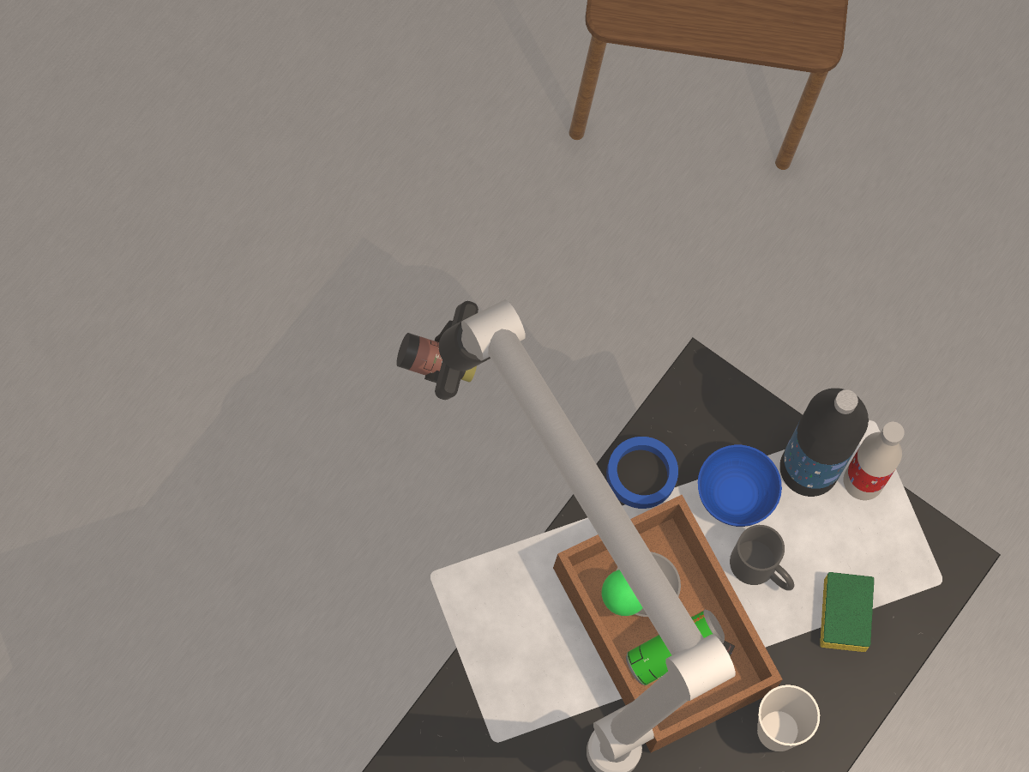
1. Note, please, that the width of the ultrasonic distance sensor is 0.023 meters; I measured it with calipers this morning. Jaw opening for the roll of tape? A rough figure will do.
about 0.1 meters
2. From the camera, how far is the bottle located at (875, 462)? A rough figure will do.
about 4.5 meters
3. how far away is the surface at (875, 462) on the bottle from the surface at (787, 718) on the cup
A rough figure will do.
about 0.4 meters
